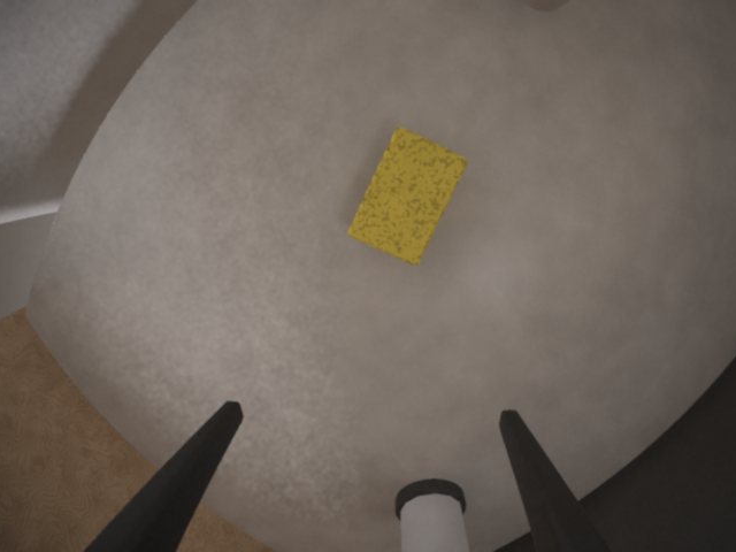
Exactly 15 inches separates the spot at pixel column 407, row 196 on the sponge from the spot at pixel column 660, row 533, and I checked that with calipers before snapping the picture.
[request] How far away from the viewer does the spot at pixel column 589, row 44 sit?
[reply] About 6.9 inches
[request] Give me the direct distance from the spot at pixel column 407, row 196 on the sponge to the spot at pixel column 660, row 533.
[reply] 15 inches
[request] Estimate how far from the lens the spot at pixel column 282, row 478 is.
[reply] About 11.3 inches
